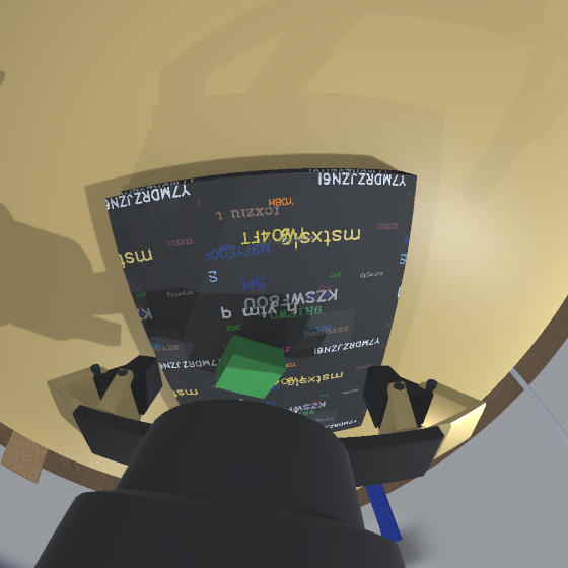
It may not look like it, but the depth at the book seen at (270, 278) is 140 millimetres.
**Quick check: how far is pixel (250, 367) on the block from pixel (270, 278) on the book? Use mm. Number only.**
53

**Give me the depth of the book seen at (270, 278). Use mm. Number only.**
140

